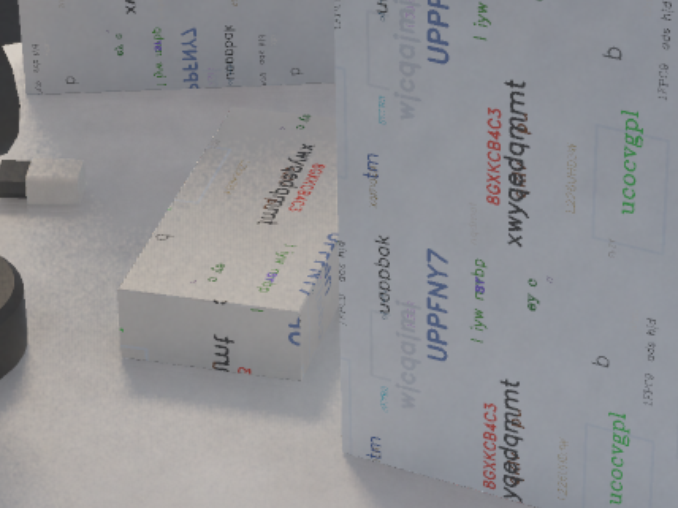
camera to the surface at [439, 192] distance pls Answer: 47.2 inches
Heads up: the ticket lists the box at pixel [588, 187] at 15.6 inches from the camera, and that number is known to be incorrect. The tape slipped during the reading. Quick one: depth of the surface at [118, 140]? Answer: 60.6 inches
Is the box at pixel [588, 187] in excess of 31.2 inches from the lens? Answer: yes
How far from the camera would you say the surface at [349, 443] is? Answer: 50.6 inches
